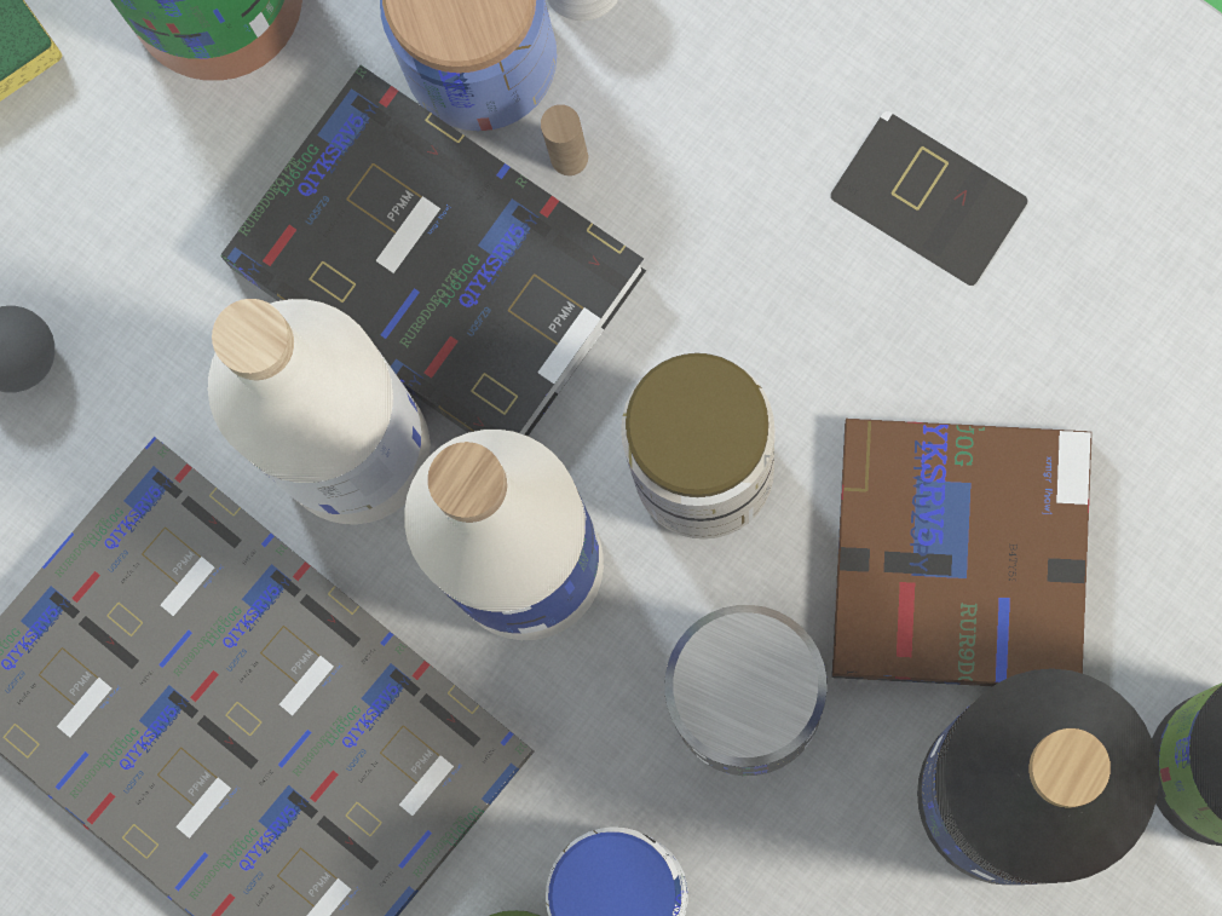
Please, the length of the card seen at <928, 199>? The span of the card seen at <928, 199> along its longest direction is 0.09 m.
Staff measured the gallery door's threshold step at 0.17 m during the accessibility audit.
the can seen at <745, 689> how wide The true width of the can seen at <745, 689> is 0.07 m.
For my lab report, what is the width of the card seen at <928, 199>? The physical width of the card seen at <928, 199> comes out to 0.05 m.
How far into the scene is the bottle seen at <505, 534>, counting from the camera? The camera is separated from the bottle seen at <505, 534> by 1.24 m.
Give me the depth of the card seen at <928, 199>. Measured from the camera, the card seen at <928, 199> is 1.5 m away.
